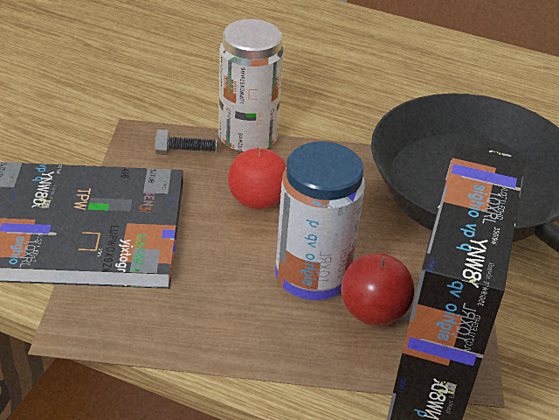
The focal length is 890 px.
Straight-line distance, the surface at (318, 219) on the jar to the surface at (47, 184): 322 mm.
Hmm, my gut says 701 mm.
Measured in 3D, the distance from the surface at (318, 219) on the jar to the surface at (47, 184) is 322 mm.
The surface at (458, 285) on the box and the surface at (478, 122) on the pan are 498 mm apart.
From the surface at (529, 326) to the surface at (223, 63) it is 424 mm.
